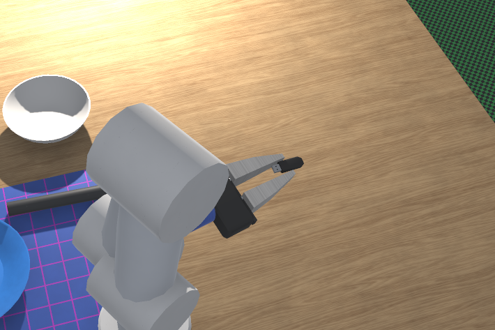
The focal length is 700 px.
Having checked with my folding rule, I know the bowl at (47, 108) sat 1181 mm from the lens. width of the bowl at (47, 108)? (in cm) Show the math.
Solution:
Distance = 118.1 cm (as stated)
Edge pixels: (3, 108), (89, 108)
Apparent size = 89 - 3 = 86 px
Real size = distance * apparent size / focal length = 118.1 * 86 / 700 = 14.5 cm
